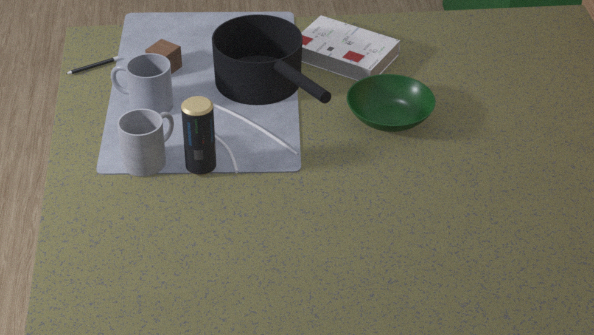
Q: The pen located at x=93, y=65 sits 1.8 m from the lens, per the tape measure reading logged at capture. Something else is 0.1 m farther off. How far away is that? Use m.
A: That would be 1.9 m.
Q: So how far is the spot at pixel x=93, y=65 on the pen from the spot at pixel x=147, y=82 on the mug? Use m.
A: I get 0.19 m.
